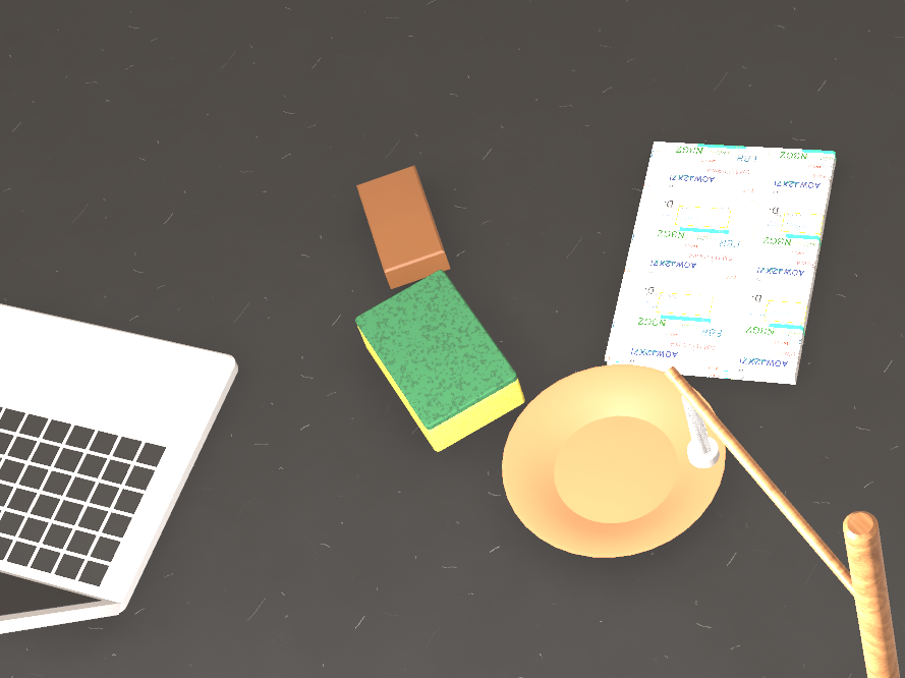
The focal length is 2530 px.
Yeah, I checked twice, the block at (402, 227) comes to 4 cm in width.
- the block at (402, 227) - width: 4 cm
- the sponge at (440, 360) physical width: 7 cm
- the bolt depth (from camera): 115 cm
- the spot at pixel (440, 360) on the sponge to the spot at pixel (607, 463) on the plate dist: 12 cm
